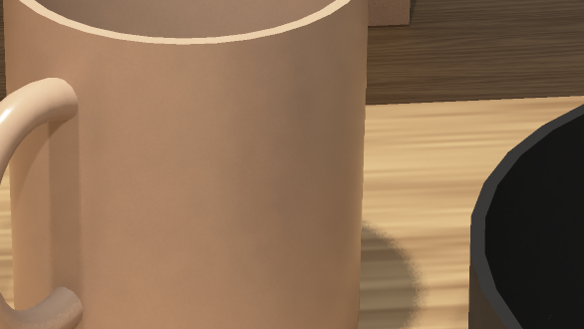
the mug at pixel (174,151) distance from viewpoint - 26.4 inches
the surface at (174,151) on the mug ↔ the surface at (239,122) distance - 0.7 inches
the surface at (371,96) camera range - 86.5 inches
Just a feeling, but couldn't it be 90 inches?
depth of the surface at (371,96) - 86.5 inches
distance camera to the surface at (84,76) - 26.3 inches
